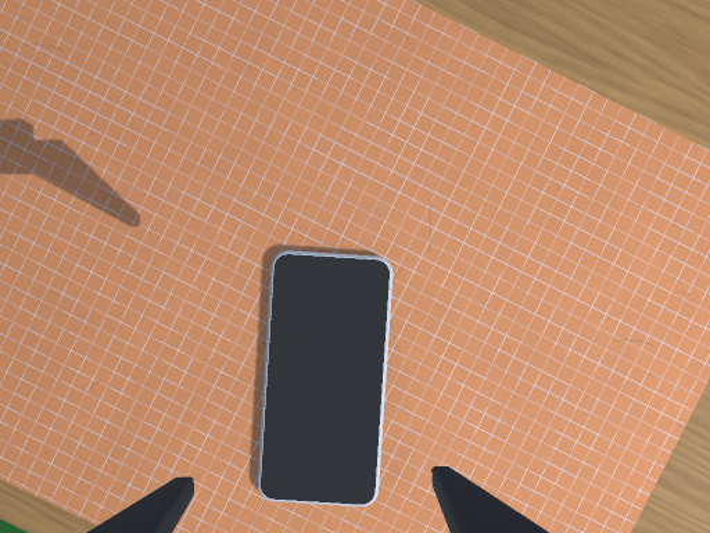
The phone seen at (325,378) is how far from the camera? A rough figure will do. Roughly 12 inches from the viewpoint.
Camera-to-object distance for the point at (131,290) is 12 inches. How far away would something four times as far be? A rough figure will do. It works out to 48 inches.
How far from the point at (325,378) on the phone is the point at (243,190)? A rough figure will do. Straight line: 5 inches.
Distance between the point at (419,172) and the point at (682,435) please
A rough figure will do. I get 8 inches.
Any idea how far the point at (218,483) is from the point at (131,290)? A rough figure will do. 5 inches
